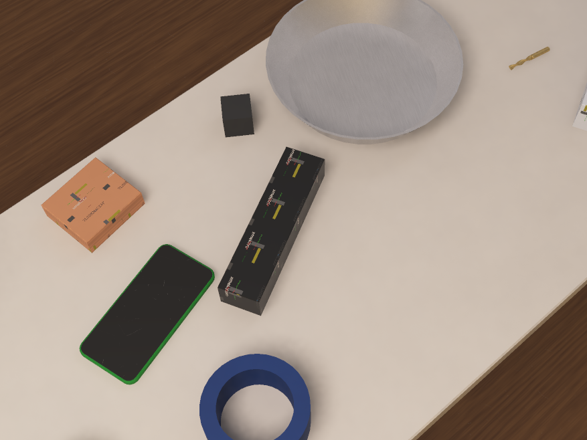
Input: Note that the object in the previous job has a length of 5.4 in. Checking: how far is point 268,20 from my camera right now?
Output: The depth is 87 in.
